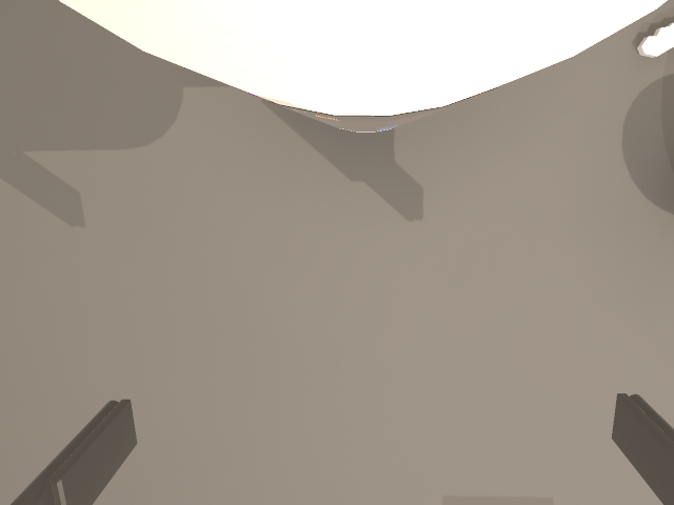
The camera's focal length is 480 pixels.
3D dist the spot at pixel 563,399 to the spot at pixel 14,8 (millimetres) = 225
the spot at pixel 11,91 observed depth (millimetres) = 160
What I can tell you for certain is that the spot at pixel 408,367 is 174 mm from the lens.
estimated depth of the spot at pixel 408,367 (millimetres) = 174
